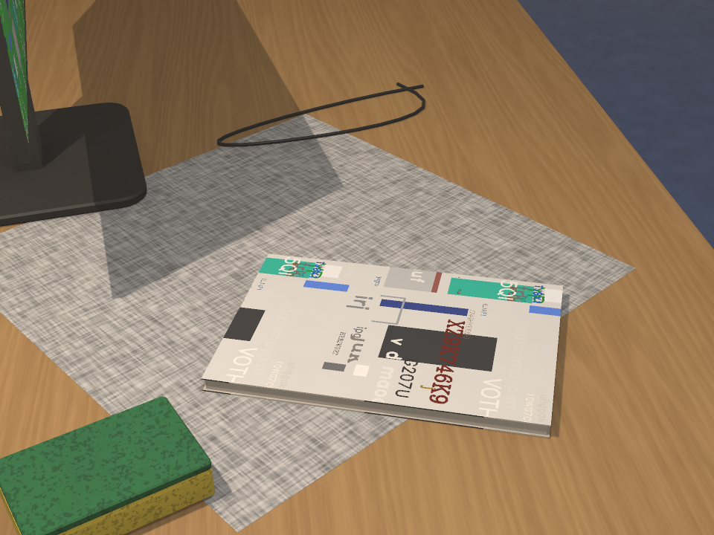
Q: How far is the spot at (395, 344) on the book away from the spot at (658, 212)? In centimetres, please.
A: 30.9 cm
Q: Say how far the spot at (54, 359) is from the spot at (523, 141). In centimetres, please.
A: 51.2 cm
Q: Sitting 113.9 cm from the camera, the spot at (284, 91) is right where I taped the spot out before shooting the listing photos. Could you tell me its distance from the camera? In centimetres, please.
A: 113.9 cm
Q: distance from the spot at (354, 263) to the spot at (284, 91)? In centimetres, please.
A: 38.4 cm
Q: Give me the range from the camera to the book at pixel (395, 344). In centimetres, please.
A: 72.9 cm
